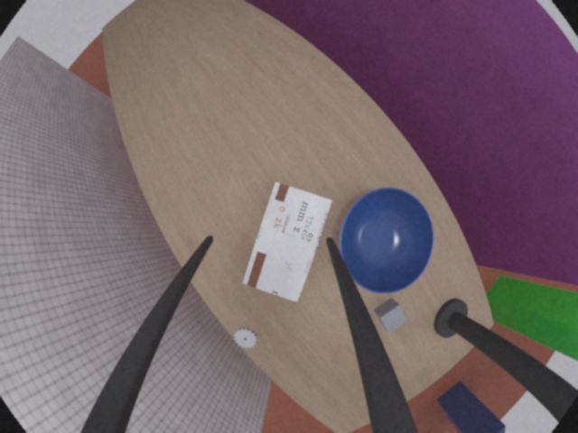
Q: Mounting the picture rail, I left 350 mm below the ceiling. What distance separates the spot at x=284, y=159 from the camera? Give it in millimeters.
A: approx. 367 mm
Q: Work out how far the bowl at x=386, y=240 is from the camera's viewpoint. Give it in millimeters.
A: approx. 347 mm
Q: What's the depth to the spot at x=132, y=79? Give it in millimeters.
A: approx. 406 mm
